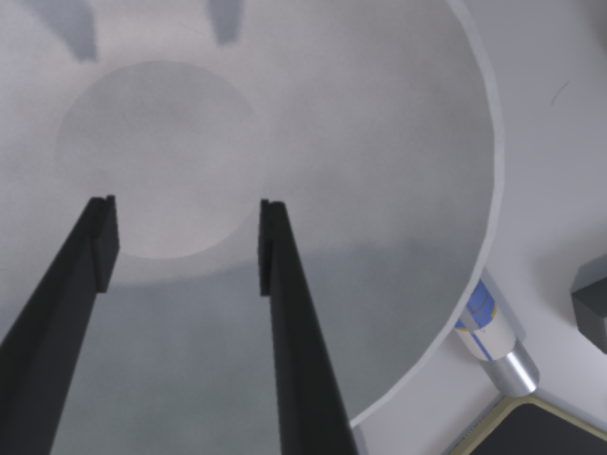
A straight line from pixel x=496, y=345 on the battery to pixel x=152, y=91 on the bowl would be 180 mm long.
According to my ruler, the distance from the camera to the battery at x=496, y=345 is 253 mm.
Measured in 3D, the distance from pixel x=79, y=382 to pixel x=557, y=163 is 210 mm.
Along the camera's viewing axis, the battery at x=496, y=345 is 253 mm out.
